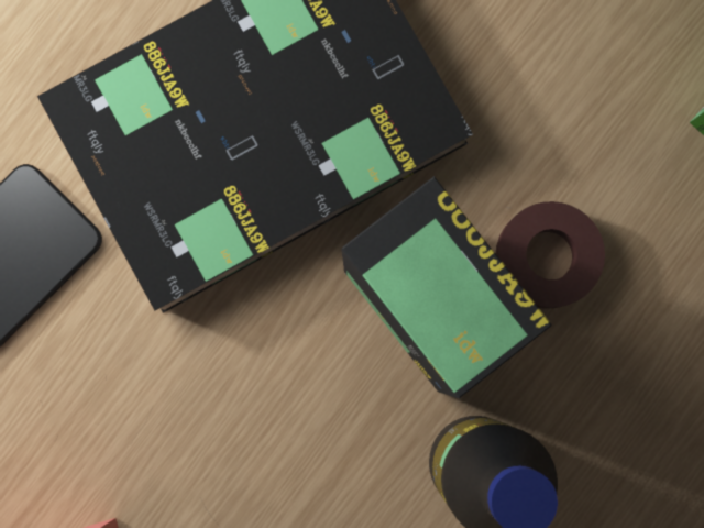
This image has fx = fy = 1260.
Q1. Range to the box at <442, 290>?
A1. 0.643 meters.

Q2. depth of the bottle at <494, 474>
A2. 0.598 meters.

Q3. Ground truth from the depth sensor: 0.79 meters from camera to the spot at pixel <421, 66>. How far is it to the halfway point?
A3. 0.395 meters.

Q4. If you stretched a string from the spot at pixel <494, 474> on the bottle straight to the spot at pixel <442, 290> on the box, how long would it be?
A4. 0.1 meters.

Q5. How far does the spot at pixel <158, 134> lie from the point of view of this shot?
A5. 0.787 meters.

